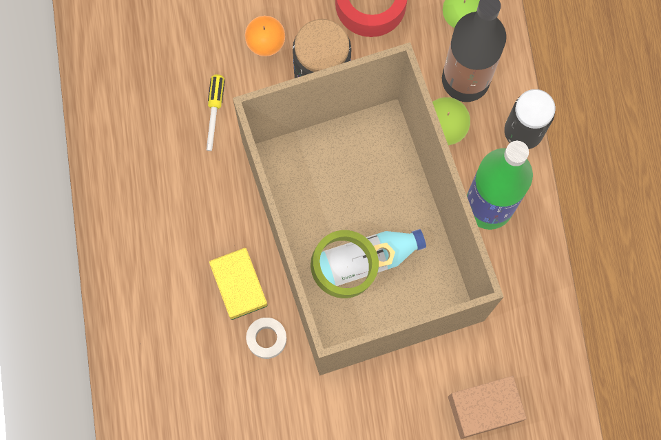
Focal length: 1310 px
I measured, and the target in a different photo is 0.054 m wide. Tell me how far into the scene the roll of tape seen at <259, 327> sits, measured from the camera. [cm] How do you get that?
Actual span ≈ 5.8 cm
Endpoints: (246, 338), (286, 338)
Span in the image = 286 - 246 = 40 px
Distance = focal length * actual span / span in the image = 1310 * 5.8 / 40 = 189.9 cm
